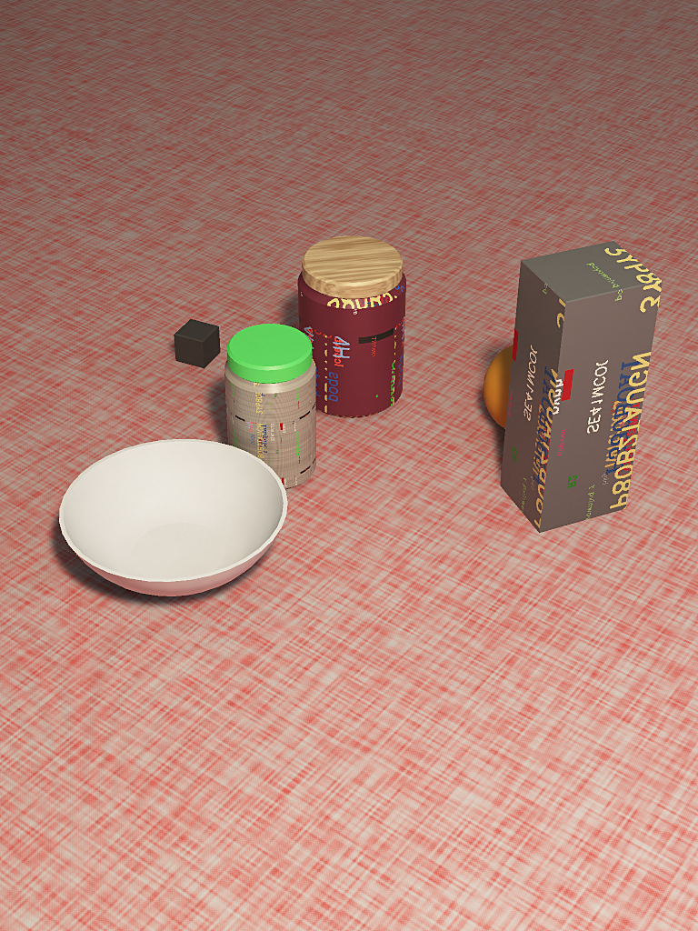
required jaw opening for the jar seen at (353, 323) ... 84 mm
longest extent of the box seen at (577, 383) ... 208 mm
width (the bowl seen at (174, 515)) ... 157 mm
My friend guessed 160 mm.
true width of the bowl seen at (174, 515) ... 157 mm
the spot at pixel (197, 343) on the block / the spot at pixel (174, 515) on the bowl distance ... 209 mm
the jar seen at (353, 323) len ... 146 mm
